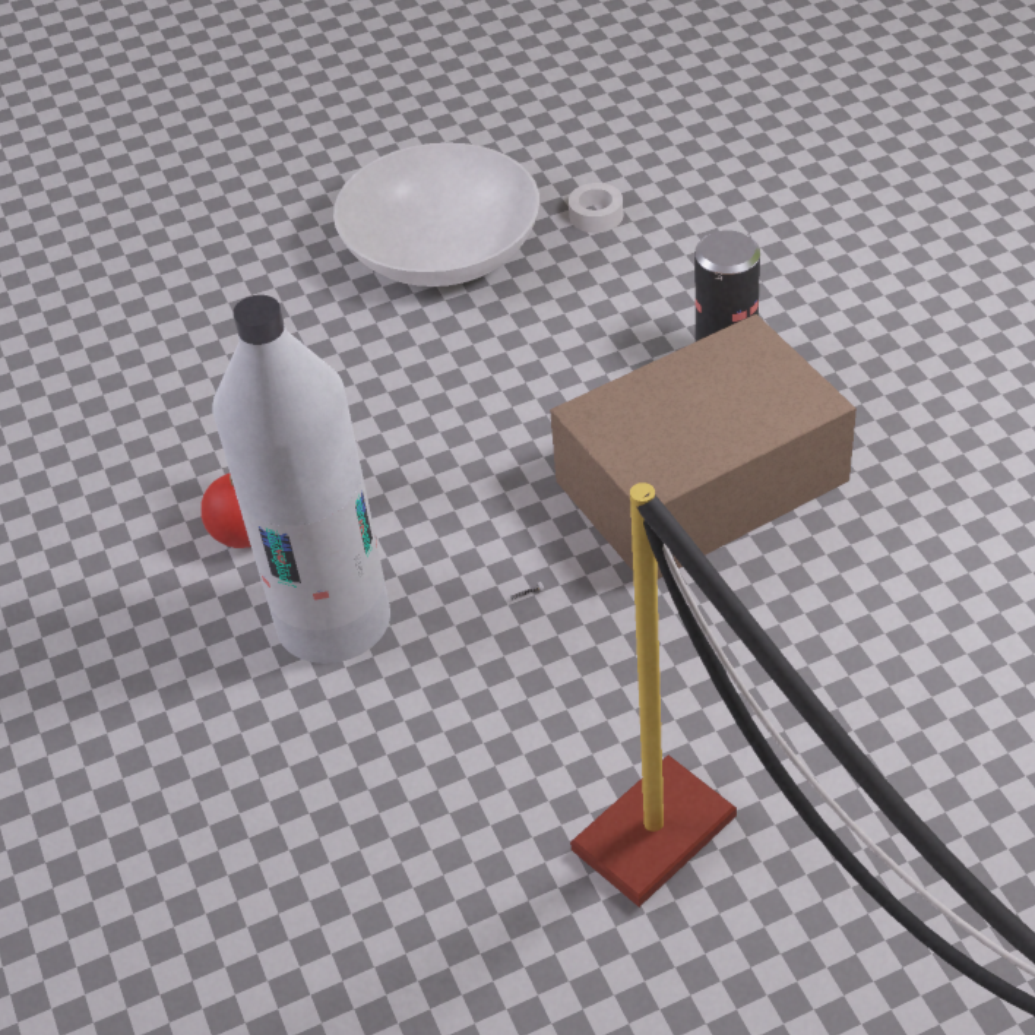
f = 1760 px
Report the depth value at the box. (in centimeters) Approx. 135 cm
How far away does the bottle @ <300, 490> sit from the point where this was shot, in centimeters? Approx. 118.3 cm
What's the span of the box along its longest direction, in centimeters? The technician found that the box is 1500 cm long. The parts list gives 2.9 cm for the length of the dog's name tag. Roughly 22.1 cm. The 1500 cm figure must have the wrong number or unit.
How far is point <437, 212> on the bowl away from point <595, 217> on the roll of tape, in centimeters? Approx. 15.3 cm
